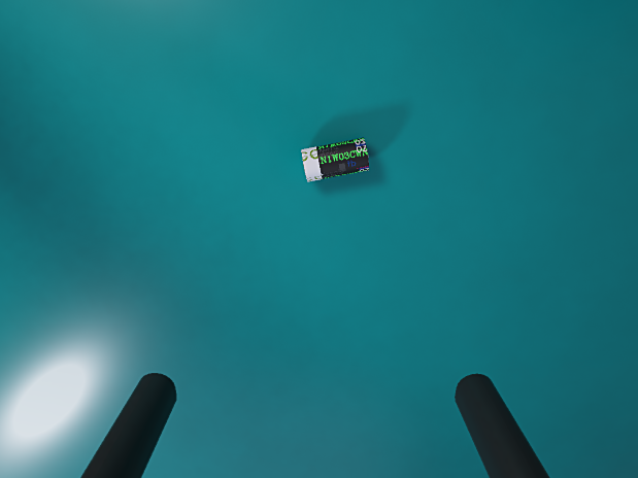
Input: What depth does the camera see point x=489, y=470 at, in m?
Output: Somewhere near 0.104 meters.
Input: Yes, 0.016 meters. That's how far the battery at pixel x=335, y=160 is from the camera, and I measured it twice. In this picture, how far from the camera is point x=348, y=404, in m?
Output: The camera is 0.406 meters from point x=348, y=404.
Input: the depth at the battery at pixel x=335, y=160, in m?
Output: 0.016 meters can't be right. It looks like about 0.29 meters.
